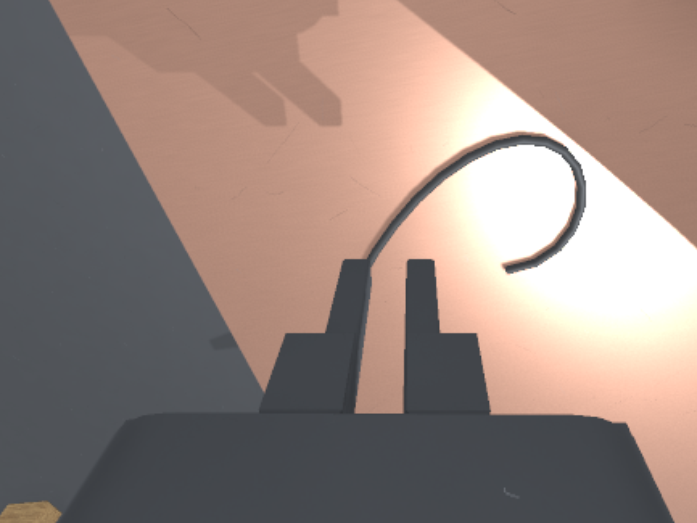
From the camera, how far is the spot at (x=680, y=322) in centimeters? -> 27.4 cm
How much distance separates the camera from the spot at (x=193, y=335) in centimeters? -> 140.7 cm
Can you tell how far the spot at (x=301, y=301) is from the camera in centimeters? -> 30.2 cm
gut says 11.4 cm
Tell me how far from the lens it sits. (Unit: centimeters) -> 30.2 cm
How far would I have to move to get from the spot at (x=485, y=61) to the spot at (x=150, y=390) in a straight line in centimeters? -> 164 cm
